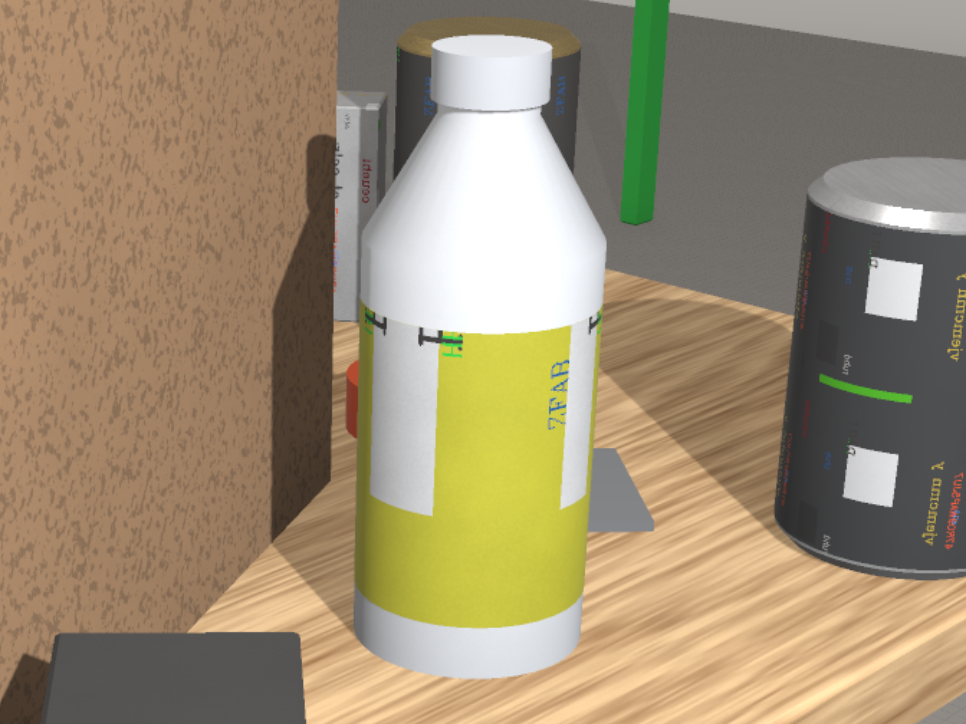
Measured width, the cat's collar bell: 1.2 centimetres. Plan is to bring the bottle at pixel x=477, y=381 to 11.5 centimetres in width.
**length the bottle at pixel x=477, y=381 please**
Roughly 16.7 centimetres.

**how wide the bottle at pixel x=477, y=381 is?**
6.1 centimetres, roughly.

